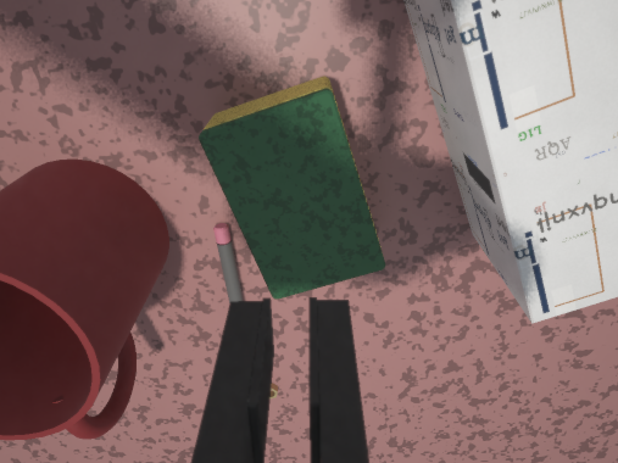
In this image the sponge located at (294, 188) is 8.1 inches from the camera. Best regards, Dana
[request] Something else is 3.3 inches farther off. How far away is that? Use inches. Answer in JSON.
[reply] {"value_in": 11.4}
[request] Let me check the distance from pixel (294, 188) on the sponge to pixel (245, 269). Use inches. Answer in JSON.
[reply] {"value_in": 3.2}
